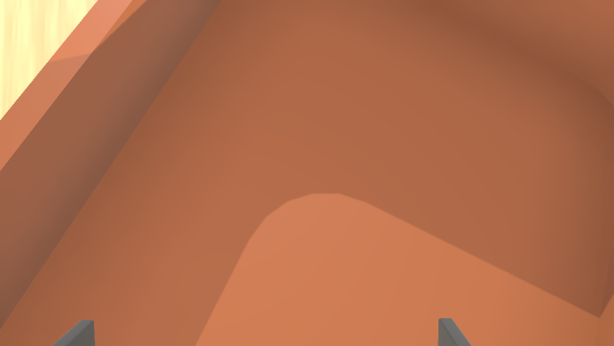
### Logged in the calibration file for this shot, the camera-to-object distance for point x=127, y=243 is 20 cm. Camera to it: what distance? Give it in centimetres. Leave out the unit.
20

